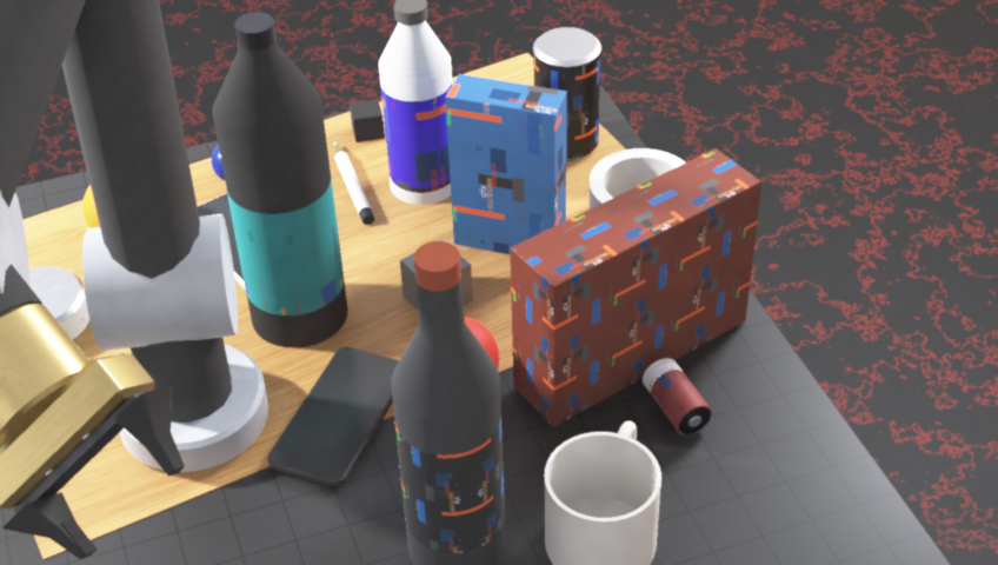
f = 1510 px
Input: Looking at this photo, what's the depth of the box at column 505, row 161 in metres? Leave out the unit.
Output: 1.36
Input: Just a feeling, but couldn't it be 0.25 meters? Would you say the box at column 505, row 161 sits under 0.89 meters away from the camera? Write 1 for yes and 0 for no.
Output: 0
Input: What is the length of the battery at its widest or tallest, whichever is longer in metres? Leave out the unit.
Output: 0.07
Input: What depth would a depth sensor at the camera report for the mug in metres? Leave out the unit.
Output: 1.2
